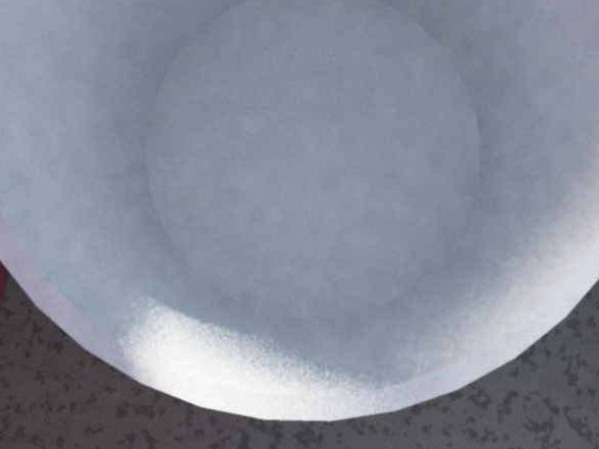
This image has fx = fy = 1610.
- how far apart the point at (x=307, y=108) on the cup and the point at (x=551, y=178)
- About 60 millimeters, straight-line.
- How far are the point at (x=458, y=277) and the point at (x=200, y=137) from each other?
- Estimated: 55 millimeters.
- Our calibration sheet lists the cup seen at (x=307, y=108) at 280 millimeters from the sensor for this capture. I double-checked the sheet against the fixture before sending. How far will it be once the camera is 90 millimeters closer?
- Going by the figure you gave, it's 190 millimeters.
